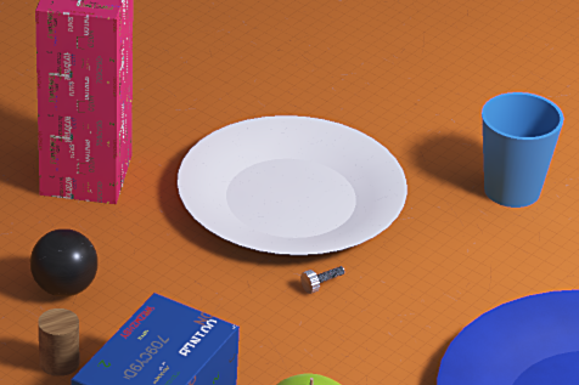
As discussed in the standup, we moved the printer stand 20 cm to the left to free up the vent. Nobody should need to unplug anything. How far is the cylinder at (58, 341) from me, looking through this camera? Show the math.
True size ≈ 5.4 cm
Opposite edges: (58, 309), (58, 375)
Size in the image = 375 − 309 = 66 px
Focal length ≈ 2360 px
Depth = focal length × true size / size in the image = 2360 × 5.4 / 66 = 193.1 cm
